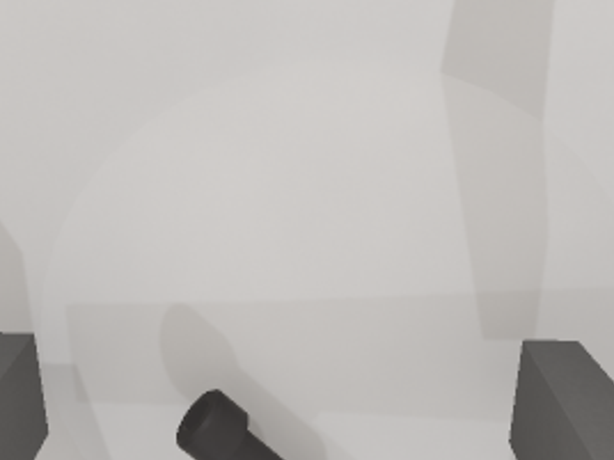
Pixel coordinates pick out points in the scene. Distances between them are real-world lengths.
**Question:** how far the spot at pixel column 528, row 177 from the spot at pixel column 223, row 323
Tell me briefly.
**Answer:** The distance is about 2.4in.

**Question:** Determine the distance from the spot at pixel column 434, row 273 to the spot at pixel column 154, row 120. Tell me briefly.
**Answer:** I get 2.3in.

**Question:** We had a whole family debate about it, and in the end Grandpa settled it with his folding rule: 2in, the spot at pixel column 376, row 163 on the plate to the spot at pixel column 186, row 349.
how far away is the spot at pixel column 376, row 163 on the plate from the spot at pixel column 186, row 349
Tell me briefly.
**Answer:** Straight line: 2in.

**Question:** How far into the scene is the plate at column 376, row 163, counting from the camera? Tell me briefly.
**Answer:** That's 4.1in.

